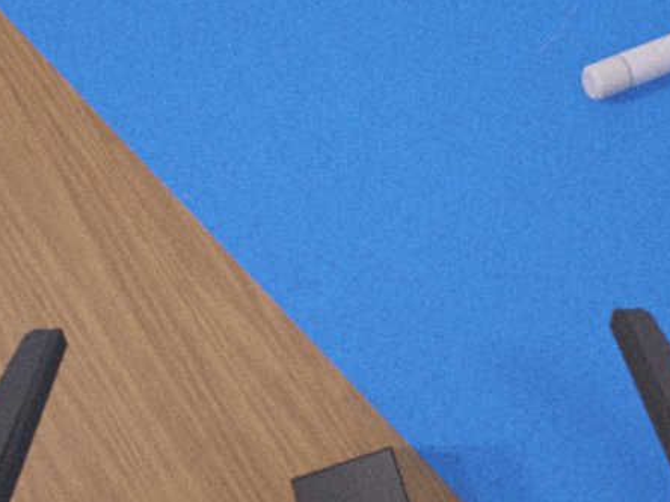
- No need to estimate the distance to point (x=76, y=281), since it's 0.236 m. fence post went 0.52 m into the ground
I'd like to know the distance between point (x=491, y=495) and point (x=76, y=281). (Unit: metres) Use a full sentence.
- The segment joining point (x=491, y=495) and point (x=76, y=281) has a length of 0.147 m.
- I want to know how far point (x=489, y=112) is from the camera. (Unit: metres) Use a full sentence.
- The scene depth at point (x=489, y=112) is 0.238 m.
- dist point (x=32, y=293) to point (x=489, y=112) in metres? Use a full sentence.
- Taking depth into account, point (x=32, y=293) and point (x=489, y=112) are 0.165 m apart.
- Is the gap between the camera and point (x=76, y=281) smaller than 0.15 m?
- no
